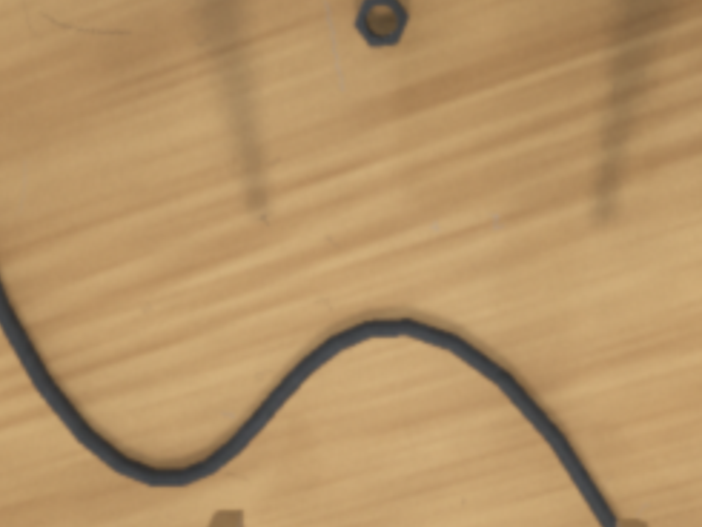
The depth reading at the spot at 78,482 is 21.5 cm.
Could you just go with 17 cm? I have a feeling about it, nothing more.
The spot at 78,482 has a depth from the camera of 21.5 cm.
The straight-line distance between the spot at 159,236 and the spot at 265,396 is 4.5 cm.
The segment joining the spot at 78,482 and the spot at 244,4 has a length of 12.3 cm.
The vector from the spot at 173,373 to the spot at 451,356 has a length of 6.4 cm.
